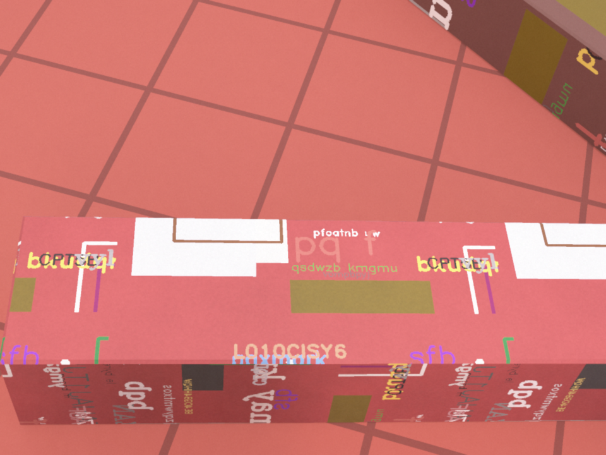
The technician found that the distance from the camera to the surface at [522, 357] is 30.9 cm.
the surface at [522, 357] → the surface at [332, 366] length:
6.3 cm
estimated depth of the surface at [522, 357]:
30.9 cm
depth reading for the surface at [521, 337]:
31.4 cm
